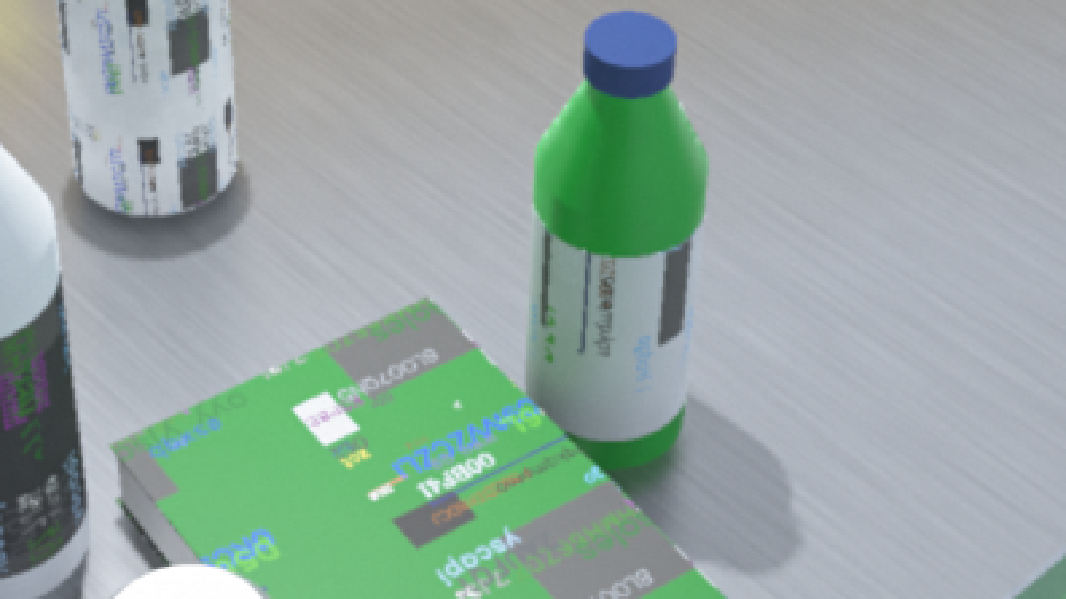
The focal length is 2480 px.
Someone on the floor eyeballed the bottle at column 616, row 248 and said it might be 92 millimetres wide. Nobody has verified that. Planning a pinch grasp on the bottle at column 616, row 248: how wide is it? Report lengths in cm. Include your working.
Depth ≈ 83.2 cm
Opposite edges: (533, 234), (699, 245)
Span in pixels = √((699 − 533)² + (245 − 234)²) = 166 px
Real span = depth × span in pixels / focal length = 83.2 × 166 / 2480 = 5.6 cm
